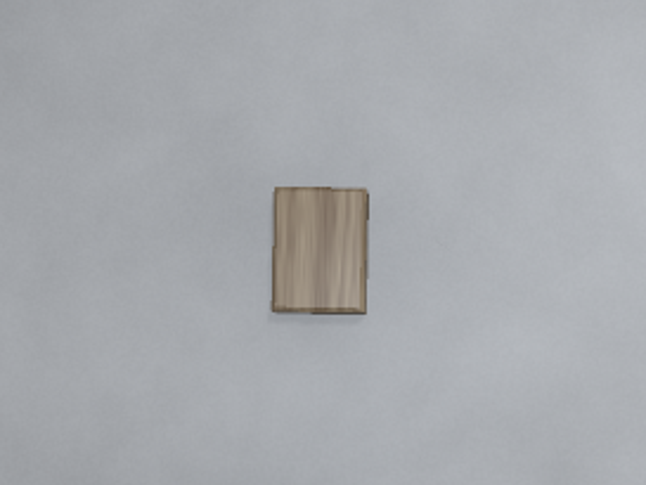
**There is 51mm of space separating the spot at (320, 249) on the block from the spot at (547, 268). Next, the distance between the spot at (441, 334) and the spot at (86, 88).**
99mm

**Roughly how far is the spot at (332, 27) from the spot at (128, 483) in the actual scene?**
It comes to 113mm.

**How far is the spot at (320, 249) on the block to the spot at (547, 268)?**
That's given as 51mm.

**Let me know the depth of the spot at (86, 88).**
The camera is 239mm from the spot at (86, 88).

